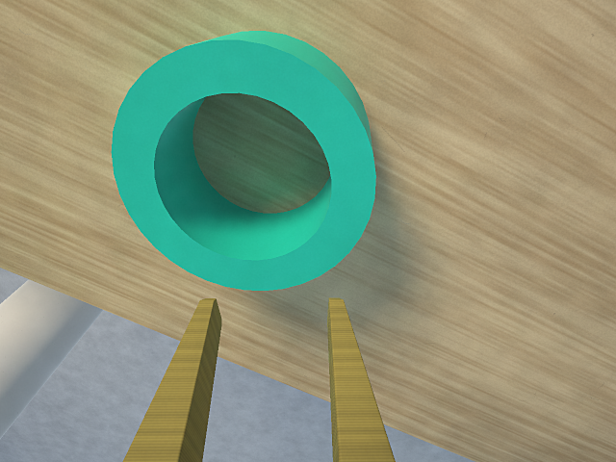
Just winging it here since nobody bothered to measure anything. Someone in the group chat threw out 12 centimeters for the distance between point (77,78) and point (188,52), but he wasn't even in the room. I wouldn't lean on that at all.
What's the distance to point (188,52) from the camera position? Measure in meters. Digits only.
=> 0.145
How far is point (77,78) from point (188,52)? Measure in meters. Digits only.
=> 0.093
